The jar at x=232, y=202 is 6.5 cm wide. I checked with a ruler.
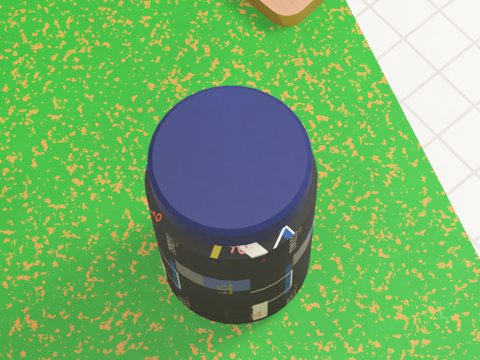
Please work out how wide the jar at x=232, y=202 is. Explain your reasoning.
Real span: about 6.5 cm (from the question)
So the width is 6.5 cm.
